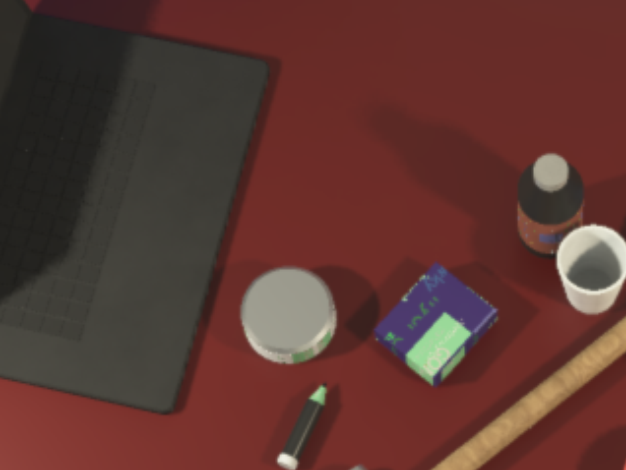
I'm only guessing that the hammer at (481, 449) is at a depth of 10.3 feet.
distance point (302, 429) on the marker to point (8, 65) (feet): 1.5
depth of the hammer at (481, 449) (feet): 8
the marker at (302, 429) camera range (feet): 8.1
